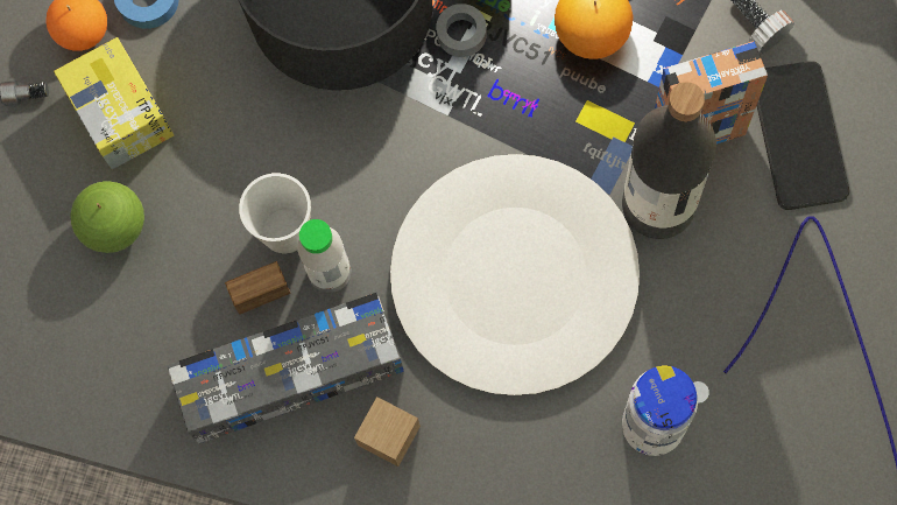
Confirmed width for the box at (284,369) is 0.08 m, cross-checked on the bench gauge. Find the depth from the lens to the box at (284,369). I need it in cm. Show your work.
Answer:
True size = 8.0 cm (from the question)
Opposite edges: (271, 329), (298, 408)
Size in the image = sqrt((298 - 271)**2 + (408 - 329)**2) = 83 px
Focal length ~ 1740 px
Depth = focal length * true size / size in the image = 1740 * 8.0 / 83 = 167.7 cm
